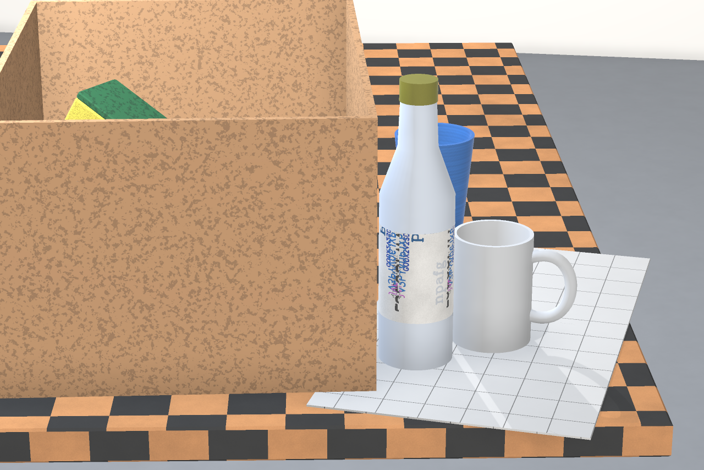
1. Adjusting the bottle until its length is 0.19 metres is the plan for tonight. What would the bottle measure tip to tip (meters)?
Along its longest axis, the bottle measures 0.24 m.
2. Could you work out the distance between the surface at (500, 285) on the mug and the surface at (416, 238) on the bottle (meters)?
Taking depth into account, the surface at (500, 285) on the mug and the surface at (416, 238) on the bottle are 0.09 m apart.
